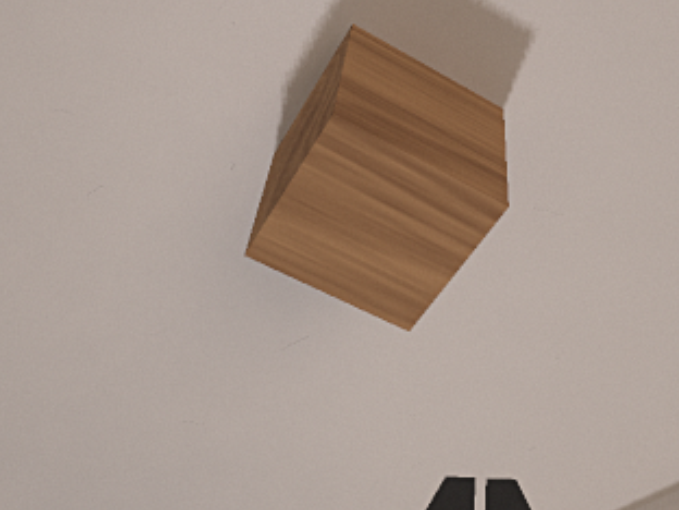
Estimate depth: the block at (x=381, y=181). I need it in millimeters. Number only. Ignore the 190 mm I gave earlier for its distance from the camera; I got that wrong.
141
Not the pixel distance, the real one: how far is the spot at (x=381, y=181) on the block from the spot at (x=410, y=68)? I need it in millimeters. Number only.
25
